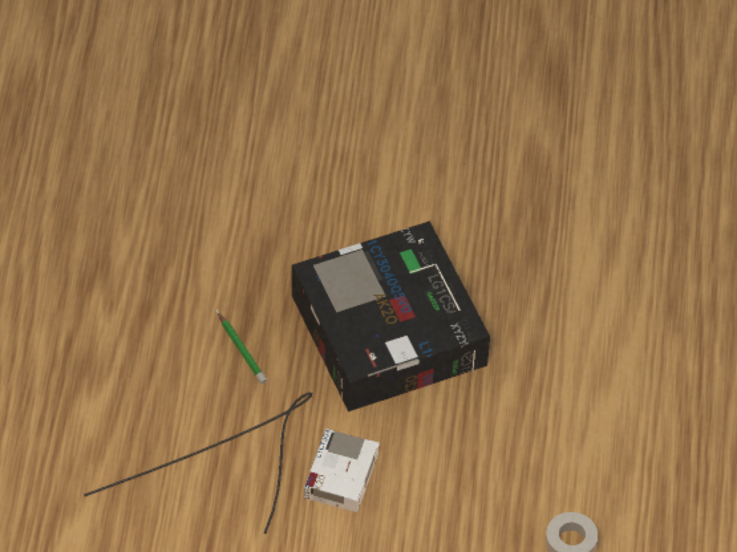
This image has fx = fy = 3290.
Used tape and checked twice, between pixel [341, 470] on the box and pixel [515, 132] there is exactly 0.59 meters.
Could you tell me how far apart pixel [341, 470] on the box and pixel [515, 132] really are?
0.59 meters.
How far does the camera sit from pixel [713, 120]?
4.33 meters.
